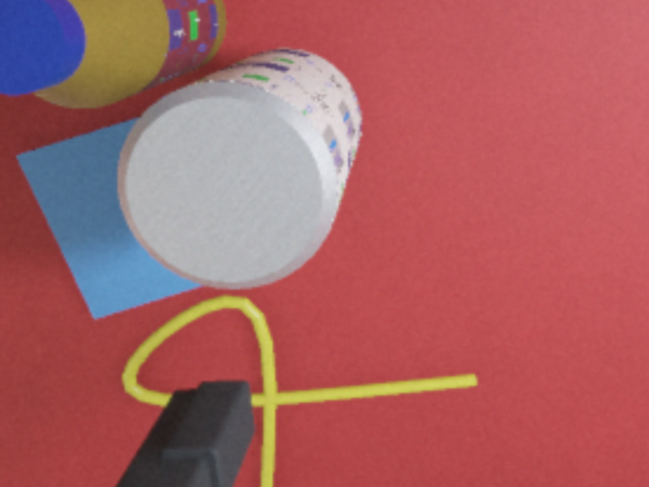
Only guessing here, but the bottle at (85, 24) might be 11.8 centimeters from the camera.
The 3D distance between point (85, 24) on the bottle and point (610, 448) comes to 32.4 centimeters.
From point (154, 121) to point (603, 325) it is 24.7 centimeters.
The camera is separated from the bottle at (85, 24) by 22.5 centimeters.
